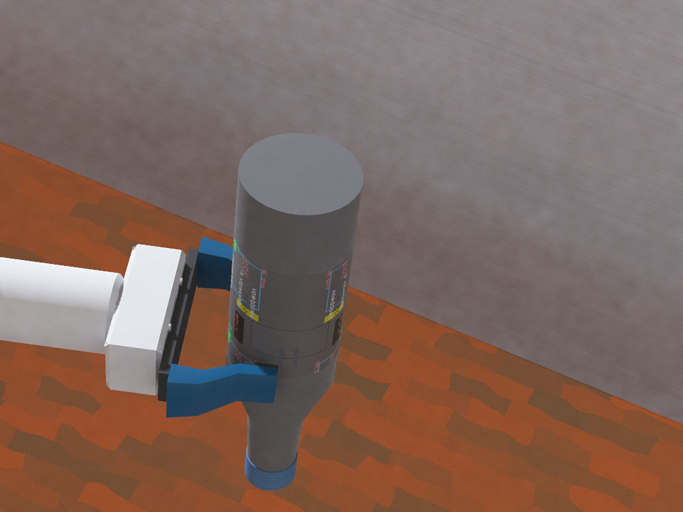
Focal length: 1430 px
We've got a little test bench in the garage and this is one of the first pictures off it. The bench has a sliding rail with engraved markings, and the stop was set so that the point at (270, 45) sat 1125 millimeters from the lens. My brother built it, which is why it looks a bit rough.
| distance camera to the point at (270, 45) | 1125 millimeters |
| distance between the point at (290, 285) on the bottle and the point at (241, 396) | 79 millimeters |
